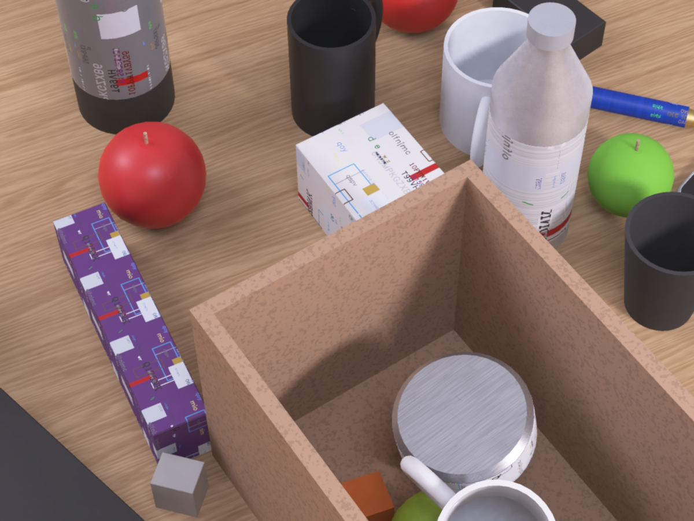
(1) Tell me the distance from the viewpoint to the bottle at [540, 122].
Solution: I'd estimate 98.6 centimeters.
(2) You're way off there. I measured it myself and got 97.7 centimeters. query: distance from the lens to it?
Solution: 97.7 centimeters.
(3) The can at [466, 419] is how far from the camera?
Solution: It's 89.4 centimeters away.
